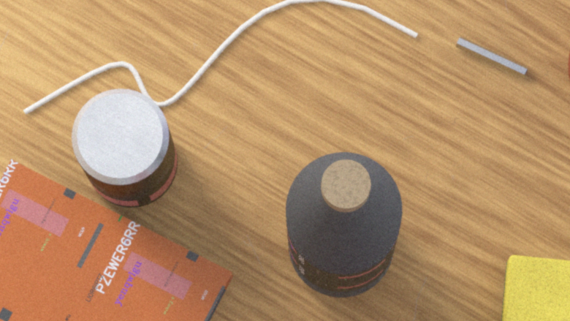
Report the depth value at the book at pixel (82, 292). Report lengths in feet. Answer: 6.1
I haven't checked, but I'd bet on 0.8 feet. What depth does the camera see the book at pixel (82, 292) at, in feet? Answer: 6.1
